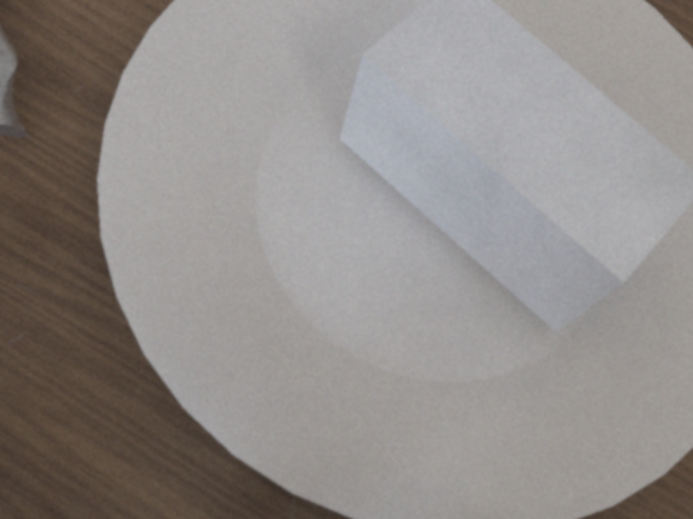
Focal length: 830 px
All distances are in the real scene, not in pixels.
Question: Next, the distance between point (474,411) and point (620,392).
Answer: 1.4 inches

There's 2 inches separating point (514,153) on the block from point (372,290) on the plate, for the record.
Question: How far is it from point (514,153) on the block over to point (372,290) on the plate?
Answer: 2 inches

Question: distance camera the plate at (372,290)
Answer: 8.2 inches

